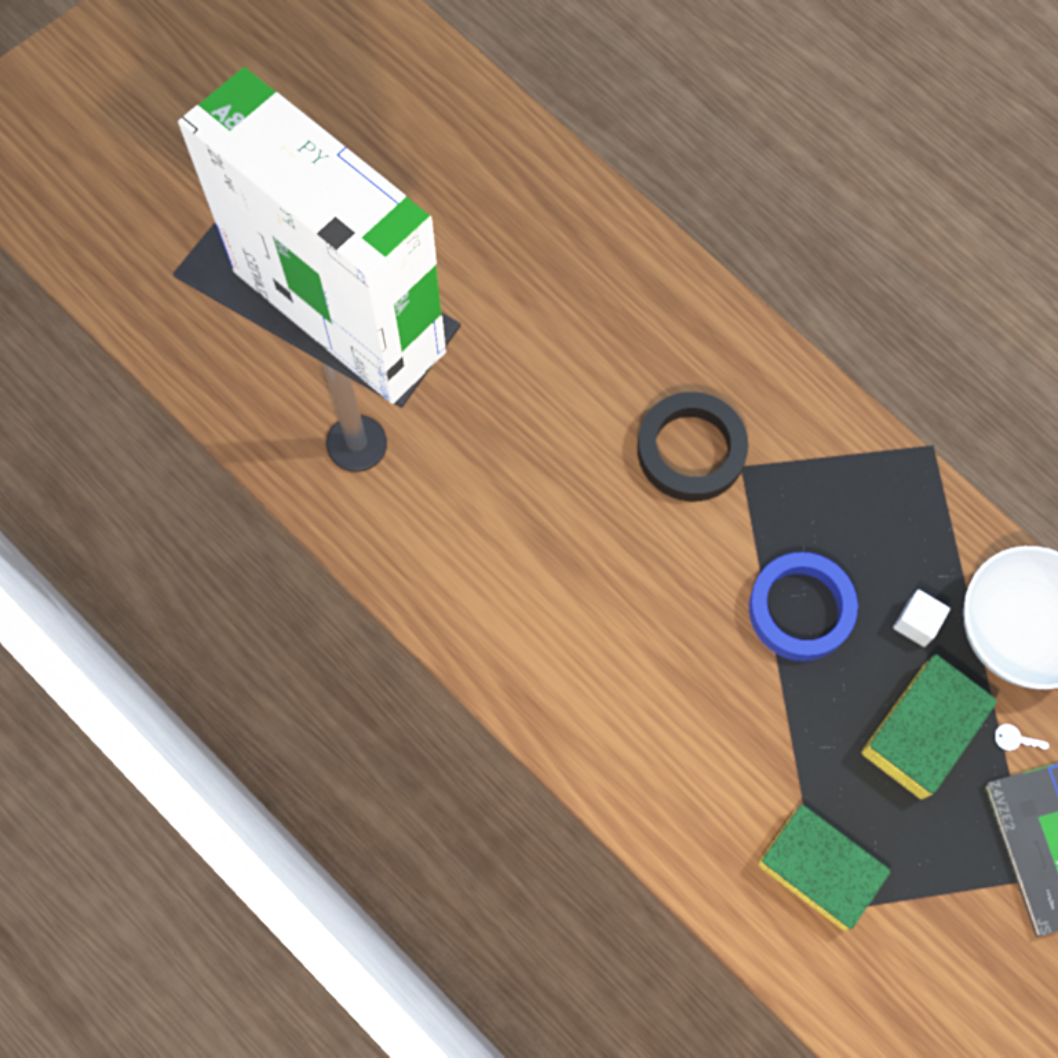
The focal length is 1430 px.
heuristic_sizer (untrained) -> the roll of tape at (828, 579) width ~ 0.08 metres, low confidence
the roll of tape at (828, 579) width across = 0.1 metres
